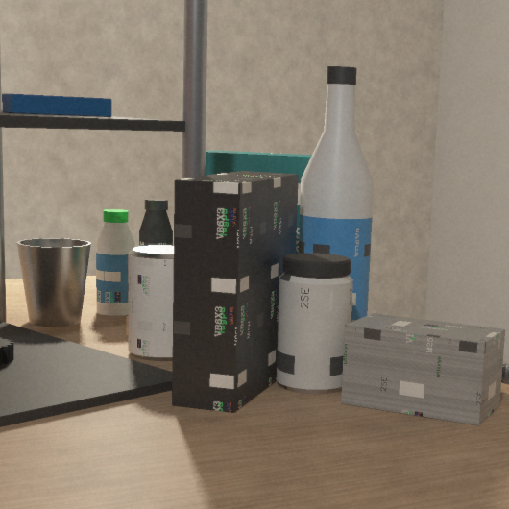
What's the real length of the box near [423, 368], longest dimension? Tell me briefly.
My estimate is 14.1 centimetres.
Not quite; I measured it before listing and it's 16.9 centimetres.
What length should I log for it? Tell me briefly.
16.9 centimetres end to end.
